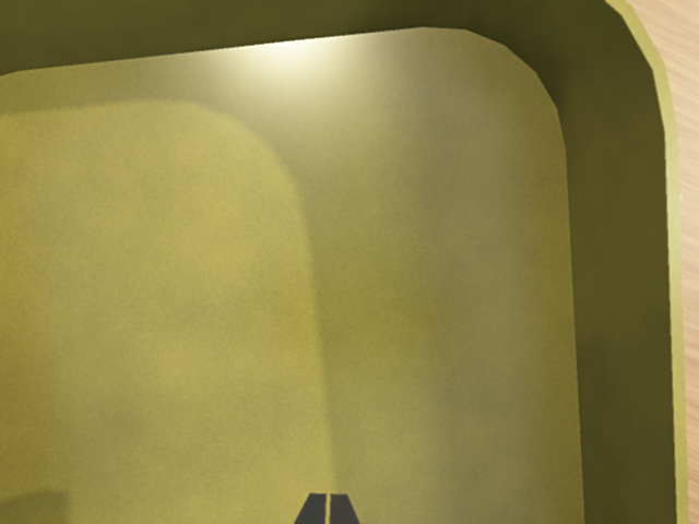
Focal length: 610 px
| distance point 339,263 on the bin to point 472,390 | 0.05 m |
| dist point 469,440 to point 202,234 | 0.09 m |
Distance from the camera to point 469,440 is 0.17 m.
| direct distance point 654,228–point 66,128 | 0.14 m |
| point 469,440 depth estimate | 0.17 m |
